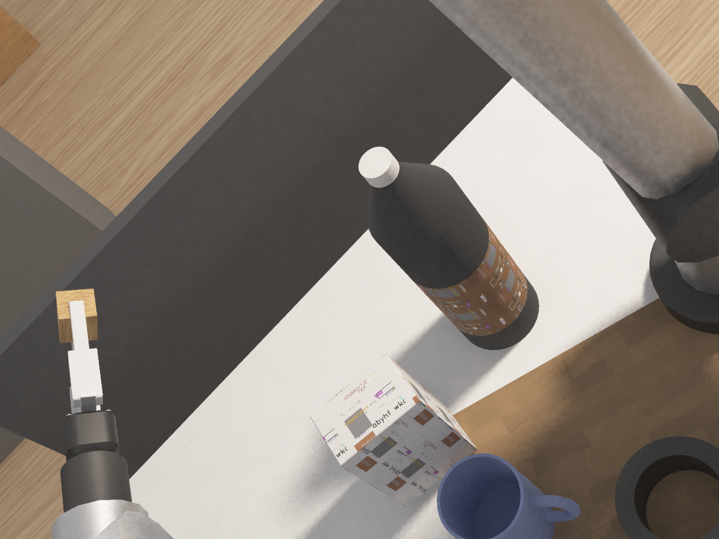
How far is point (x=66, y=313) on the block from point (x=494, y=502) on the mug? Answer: 0.441m
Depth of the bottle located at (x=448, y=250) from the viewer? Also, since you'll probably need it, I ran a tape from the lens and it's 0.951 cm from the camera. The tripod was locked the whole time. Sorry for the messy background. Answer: I think there's been a mix-up: it looks like 0.951m, not 0.951 cm.
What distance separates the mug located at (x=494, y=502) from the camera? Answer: 1.051m
